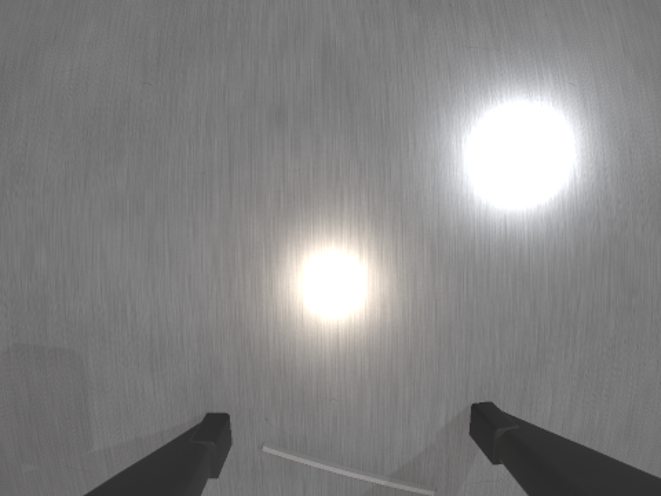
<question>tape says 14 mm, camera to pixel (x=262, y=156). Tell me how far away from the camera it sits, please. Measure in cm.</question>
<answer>That 14 mm doesn't fit this picture. I'd estimate 13.6 centimeters.</answer>
